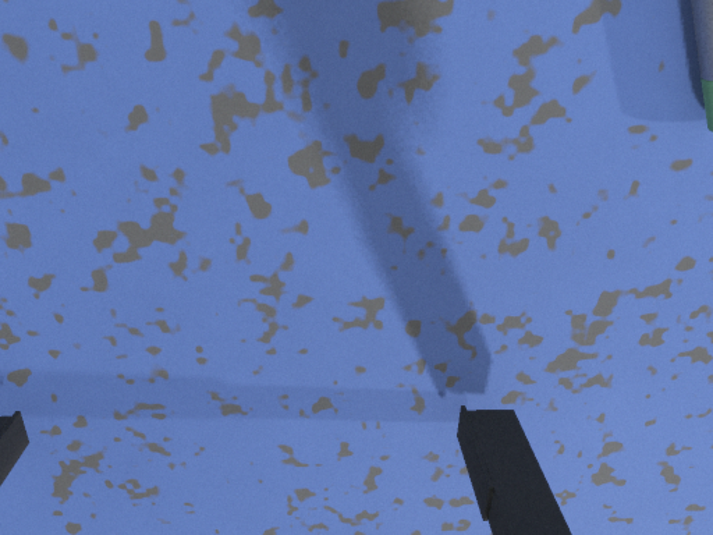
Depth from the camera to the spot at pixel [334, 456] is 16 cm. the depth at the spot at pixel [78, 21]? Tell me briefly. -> Depth: 11 cm.
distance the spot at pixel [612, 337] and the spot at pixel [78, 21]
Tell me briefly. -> I get 14 cm.
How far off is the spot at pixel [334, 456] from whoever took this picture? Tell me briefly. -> 16 cm.
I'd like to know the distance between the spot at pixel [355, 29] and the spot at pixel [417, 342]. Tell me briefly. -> It comes to 8 cm.
